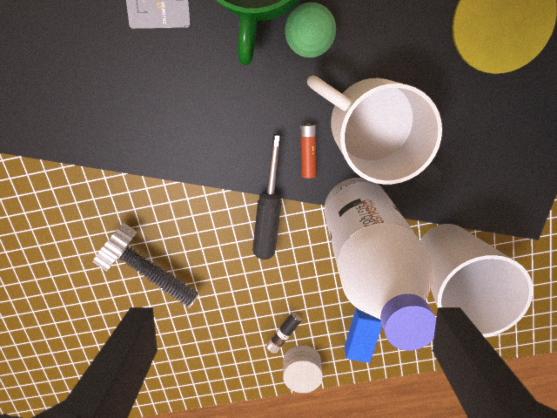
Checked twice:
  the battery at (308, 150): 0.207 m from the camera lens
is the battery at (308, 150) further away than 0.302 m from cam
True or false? false
